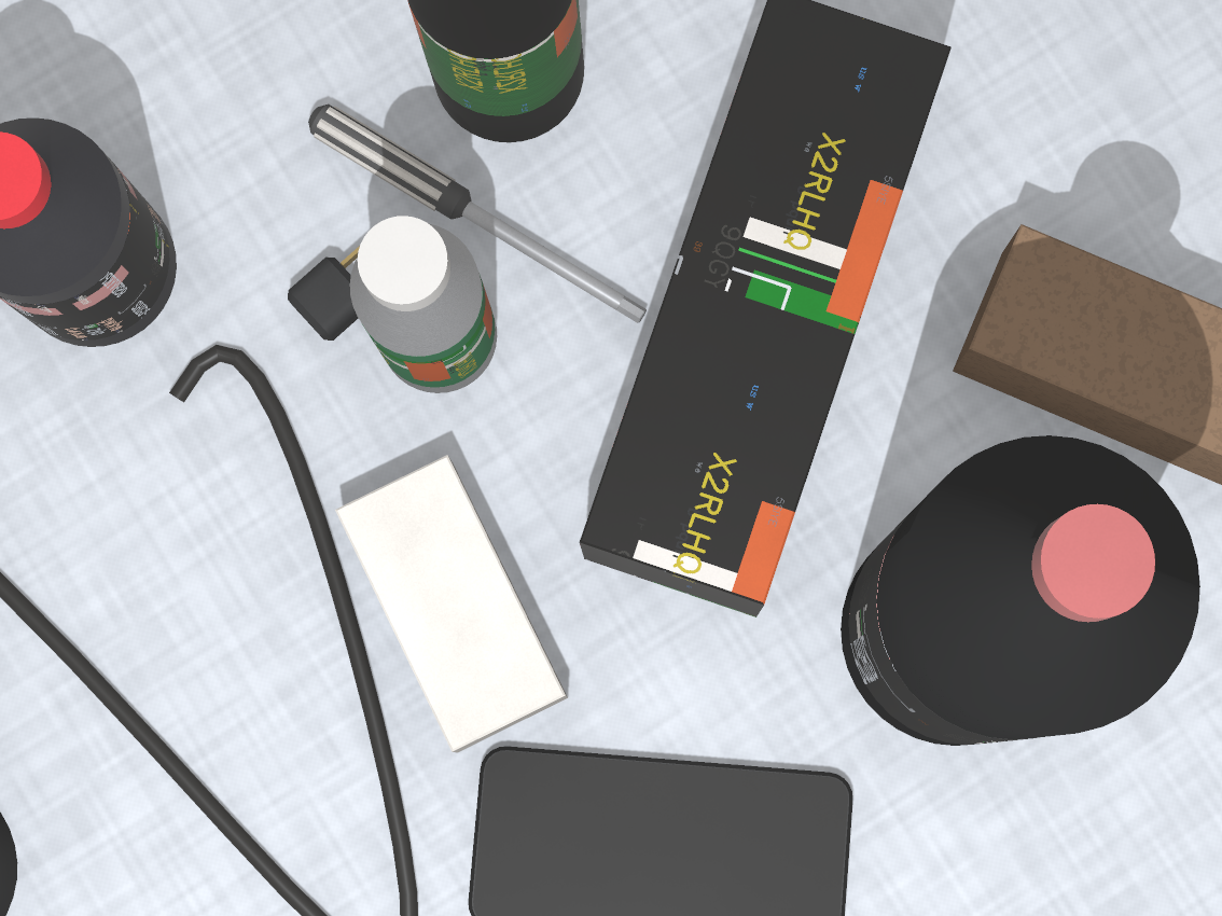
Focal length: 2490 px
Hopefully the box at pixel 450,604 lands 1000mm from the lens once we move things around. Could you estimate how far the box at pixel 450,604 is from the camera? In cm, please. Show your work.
Real size ≈ 4.7 cm
Edges: (394, 631), (507, 576)
Size in pixels = √((507 − 394)² + (631 − 576)²) = 126 px
Depth = focal length × real size ÷ size in pixels = 2490 × 4.7 ÷ 126 = 92.9 cm
